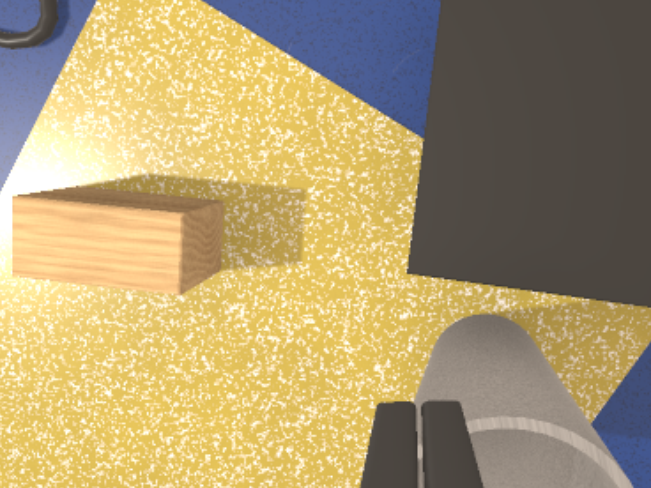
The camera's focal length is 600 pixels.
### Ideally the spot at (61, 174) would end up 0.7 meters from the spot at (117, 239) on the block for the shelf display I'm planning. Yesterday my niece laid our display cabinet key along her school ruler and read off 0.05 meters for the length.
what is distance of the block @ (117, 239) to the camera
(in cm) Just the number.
23.3

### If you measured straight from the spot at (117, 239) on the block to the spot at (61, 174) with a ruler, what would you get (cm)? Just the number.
6.6

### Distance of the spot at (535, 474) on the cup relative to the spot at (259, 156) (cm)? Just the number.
16.3

